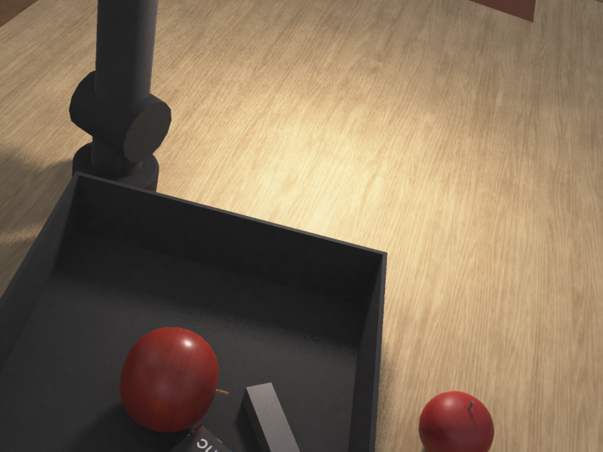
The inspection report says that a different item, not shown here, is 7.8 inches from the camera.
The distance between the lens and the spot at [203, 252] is 29.8 inches.
